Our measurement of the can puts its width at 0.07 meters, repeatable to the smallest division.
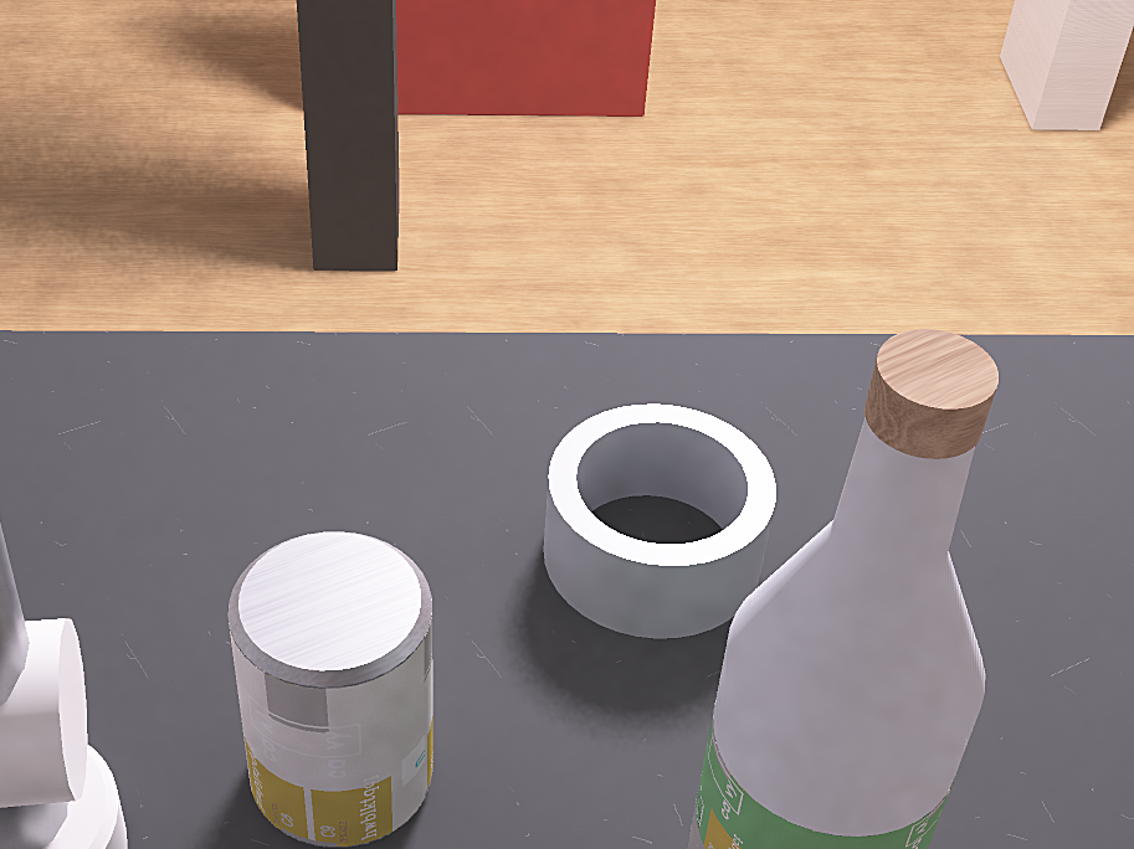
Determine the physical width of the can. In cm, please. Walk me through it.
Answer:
Actual size = 7.0 cm (given)
There's nothing to calculate: the width is 7.0 cm.
